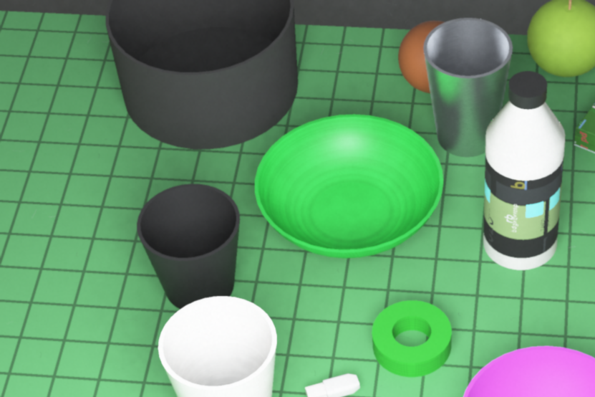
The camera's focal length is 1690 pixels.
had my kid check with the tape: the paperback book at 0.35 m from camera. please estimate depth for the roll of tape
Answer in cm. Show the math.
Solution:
Physical size ≈ 6.3 cm
Endpoints: (372, 338), (450, 338)
Apparent size = 450 - 372 = 78 px
Distance = focal length · physical size / apparent size = 1690 · 6.3 / 78 = 136.5 cm
